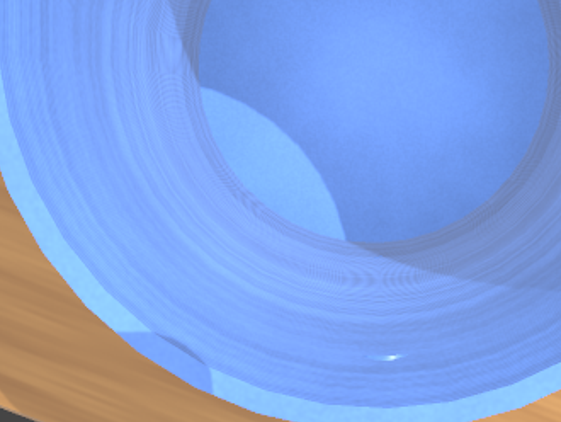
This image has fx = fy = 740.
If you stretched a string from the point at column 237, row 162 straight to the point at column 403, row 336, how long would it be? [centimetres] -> Approximately 8.5 centimeters.
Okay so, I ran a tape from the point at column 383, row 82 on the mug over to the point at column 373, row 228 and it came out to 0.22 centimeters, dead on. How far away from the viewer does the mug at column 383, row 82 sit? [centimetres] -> Approximately 17.8 centimeters.
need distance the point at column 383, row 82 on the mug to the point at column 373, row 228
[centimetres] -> 0.22 centimeters can't be right. It looks like about 3.6 centimeters.
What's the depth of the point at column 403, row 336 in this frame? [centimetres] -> Approximately 11.2 centimeters.
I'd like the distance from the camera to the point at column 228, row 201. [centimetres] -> Approximately 16.2 centimeters.
